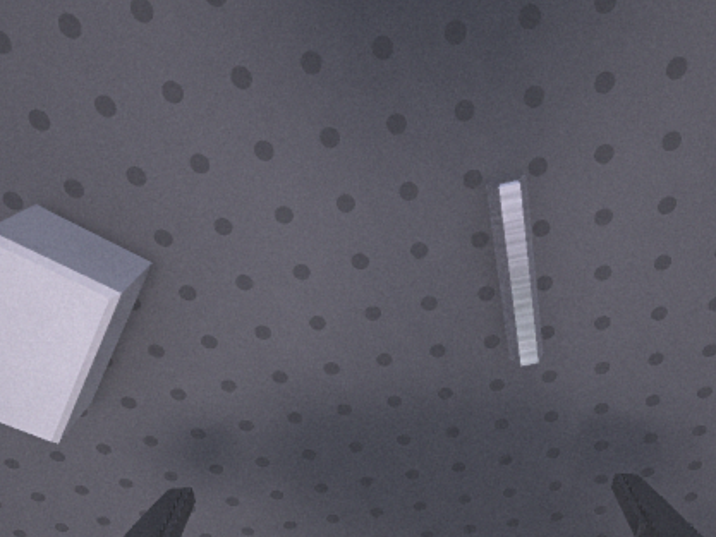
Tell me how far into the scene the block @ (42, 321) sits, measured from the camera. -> Approx. 11.7 cm.
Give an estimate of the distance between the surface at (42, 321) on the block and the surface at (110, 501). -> Approx. 8.1 cm.
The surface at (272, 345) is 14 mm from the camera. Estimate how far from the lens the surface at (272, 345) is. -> Roughly 14 cm. The 14 mm figure must have the wrong number or unit.
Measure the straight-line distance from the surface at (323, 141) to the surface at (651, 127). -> Approx. 7.2 cm.
